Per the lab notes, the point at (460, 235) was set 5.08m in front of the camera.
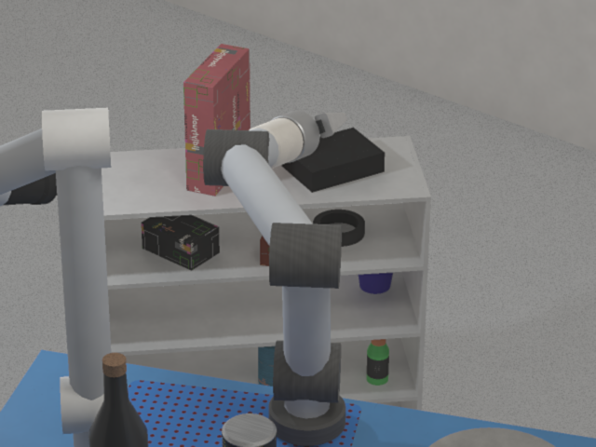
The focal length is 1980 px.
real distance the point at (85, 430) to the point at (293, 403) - 0.34m
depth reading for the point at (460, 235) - 5.08m
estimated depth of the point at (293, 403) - 2.82m
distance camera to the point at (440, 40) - 5.64m
